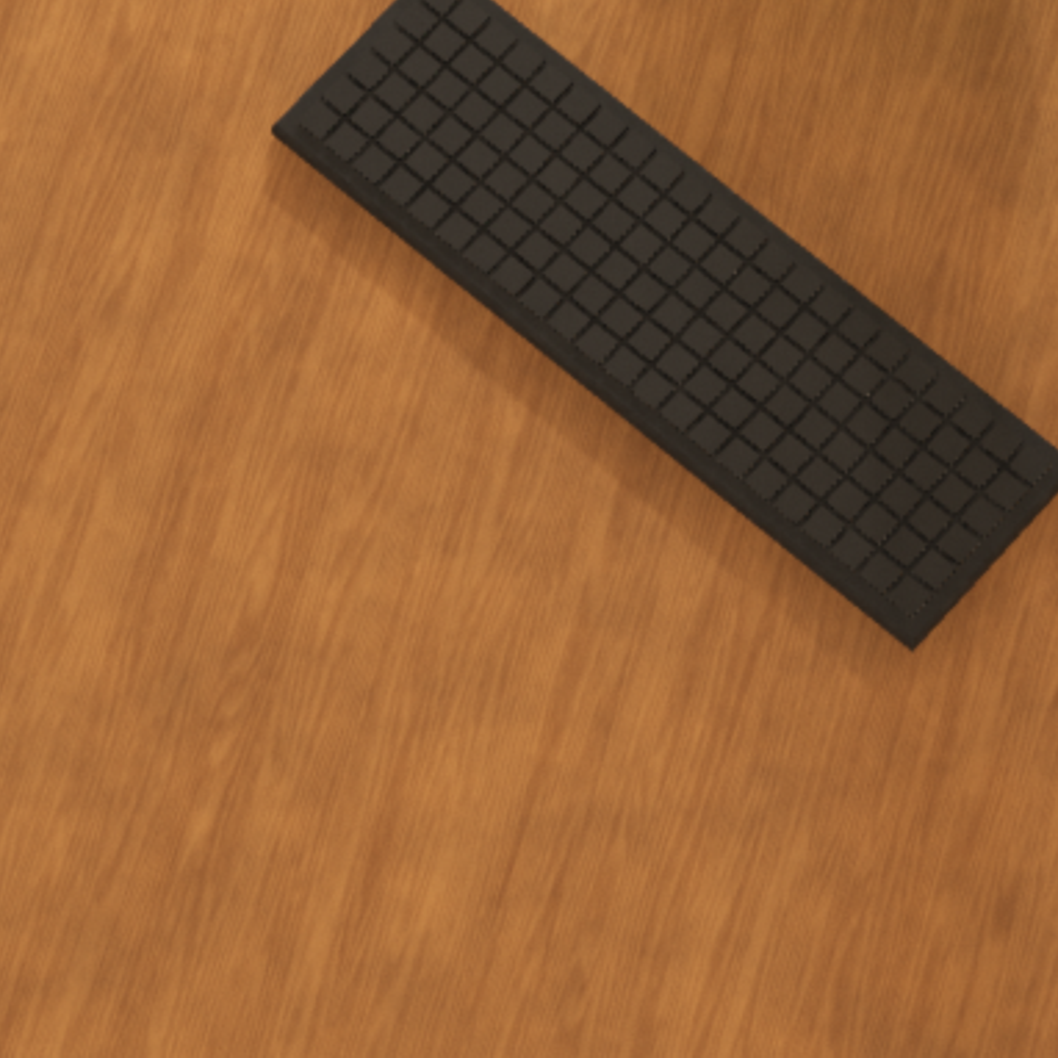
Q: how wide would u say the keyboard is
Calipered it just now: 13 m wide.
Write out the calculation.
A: 13 m can't be right, so I'll go by the picture.
Depth ~ 429.7 cm
Edges: (597, 394), (749, 206)
Size in the image = sqrt((749 - 597)**2 + (394 - 206)**2) = 242 px
Focal length ~ 8400 px
Physical size = depth * size in the image / focal length = 429.7 * 242 / 8400 = 12.4 cm
